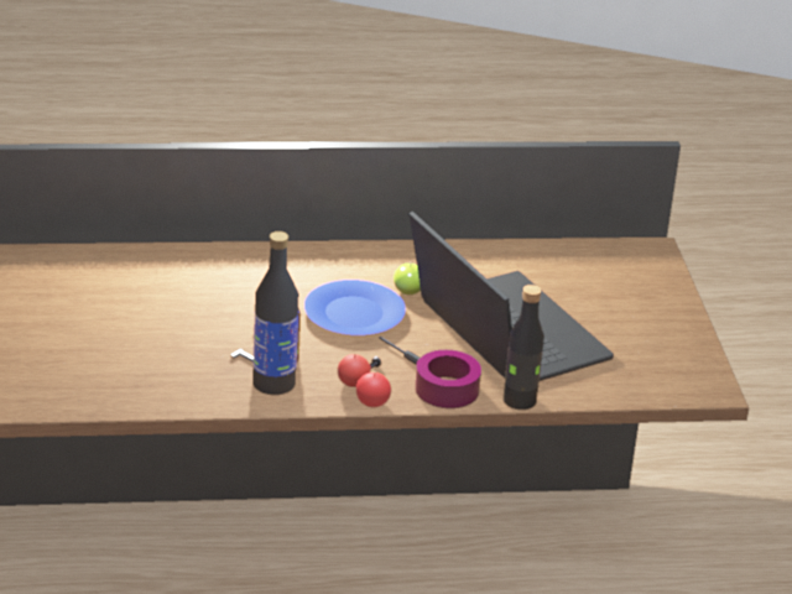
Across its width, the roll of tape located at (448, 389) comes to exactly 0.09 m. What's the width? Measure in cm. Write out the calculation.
Actual span ≈ 9.0 cm (as stated)
Answer: 9.0 cm
